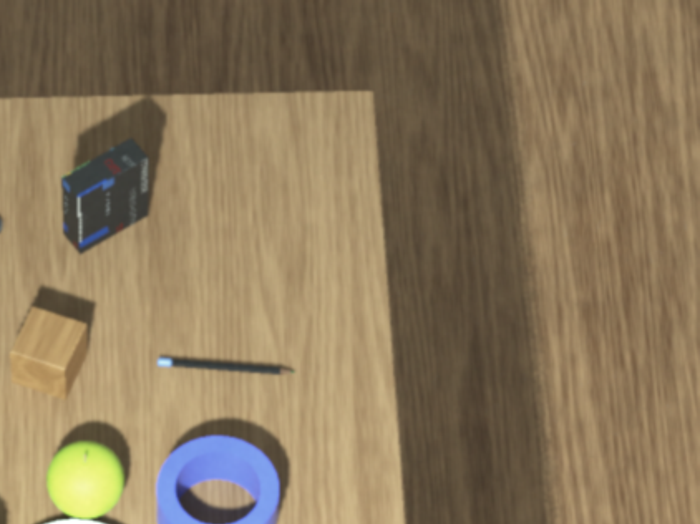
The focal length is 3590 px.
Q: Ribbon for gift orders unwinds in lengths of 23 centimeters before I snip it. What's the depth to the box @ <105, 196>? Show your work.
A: True size: about 9.1 cm
Opposite edges: (63, 220), (148, 171)
Apparent size = sqrt((148 - 63)^2 + (220 - 171)^2) = 98 px
Distance = focal length * true size / apparent size = 3590 * 9.1 / 98 = 333.4 cm
